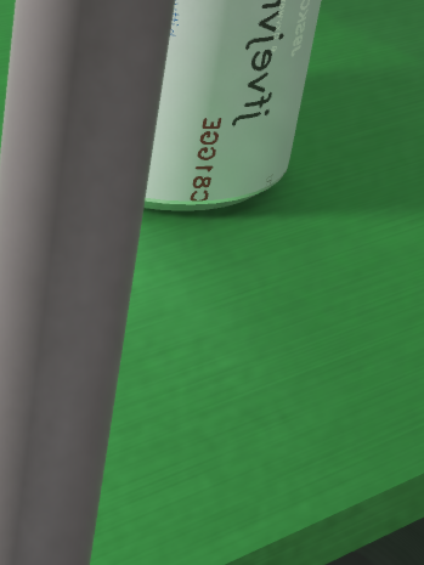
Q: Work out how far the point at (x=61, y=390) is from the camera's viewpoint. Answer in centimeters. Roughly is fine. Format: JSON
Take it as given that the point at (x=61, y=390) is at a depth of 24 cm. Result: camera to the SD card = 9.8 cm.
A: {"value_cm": 24}
